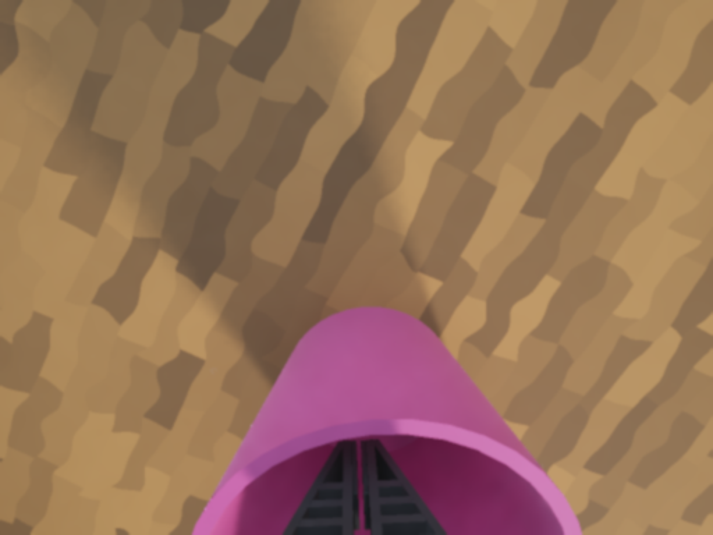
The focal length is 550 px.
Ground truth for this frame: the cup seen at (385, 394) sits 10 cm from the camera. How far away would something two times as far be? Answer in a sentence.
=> That would be 20 cm.
